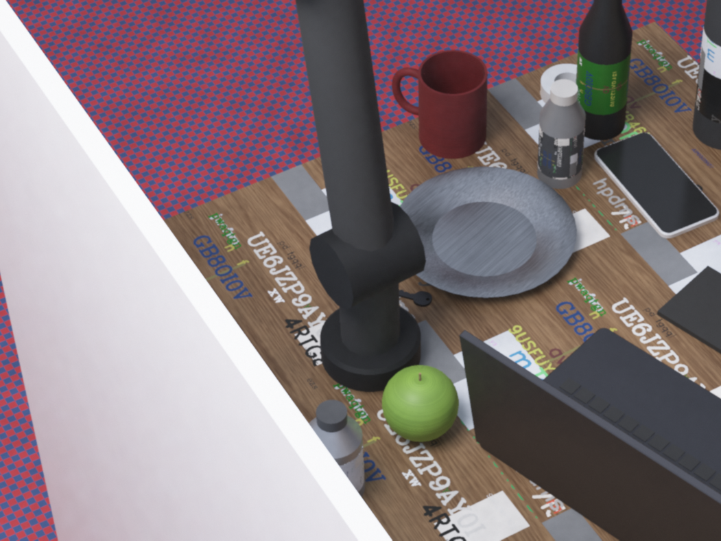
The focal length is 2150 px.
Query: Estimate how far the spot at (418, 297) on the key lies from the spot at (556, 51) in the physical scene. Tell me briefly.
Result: Just about 1.7m.
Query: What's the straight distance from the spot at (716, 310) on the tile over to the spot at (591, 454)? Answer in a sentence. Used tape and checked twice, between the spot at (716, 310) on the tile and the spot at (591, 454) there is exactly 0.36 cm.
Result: 0.36 cm can't be right. It looks like about 0.36m.
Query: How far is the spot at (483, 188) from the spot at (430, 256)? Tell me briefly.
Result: Roughly 0.12m.
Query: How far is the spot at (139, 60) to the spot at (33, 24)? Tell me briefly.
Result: ~0.23m
